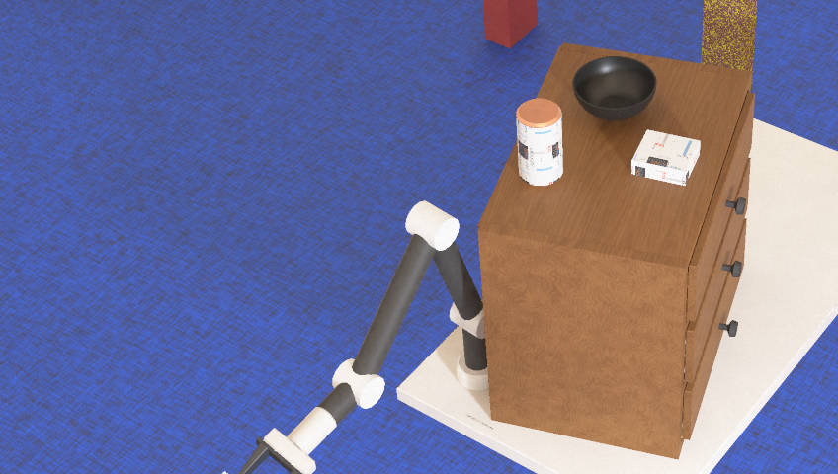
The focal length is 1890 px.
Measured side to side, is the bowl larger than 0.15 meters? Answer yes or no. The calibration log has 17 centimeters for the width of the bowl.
yes

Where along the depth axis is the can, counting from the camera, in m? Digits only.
3.72

